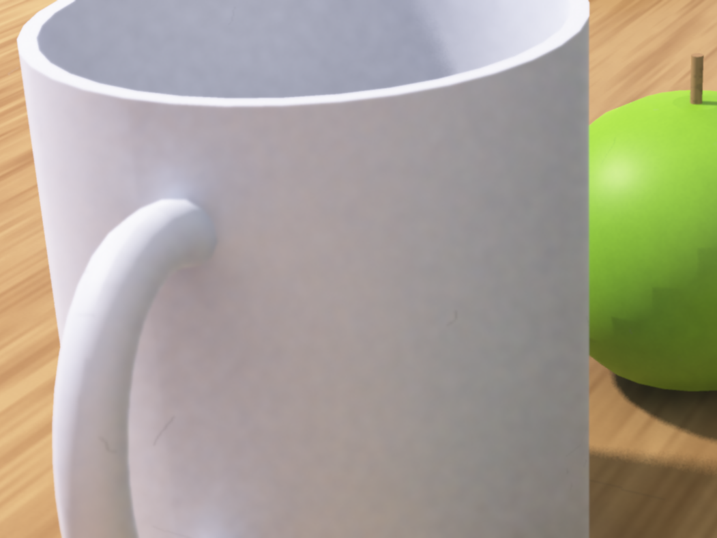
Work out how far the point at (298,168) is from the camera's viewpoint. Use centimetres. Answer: 24 cm.
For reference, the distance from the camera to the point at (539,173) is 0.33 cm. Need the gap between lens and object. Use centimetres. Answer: 0.33 cm can't be right. It looks like about 26 cm.
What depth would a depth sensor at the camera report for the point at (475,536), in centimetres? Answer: 27 cm.
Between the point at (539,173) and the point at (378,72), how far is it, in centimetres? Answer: 8 cm.
